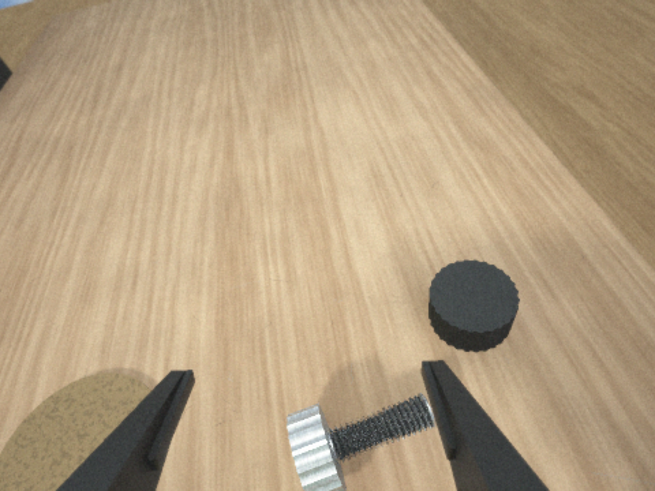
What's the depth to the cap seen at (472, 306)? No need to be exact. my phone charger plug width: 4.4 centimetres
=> 21 centimetres
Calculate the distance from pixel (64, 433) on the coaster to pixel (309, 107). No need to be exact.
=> 32 centimetres
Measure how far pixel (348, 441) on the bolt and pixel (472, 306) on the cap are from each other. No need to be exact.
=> 9 centimetres
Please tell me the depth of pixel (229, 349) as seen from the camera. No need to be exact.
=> 24 centimetres
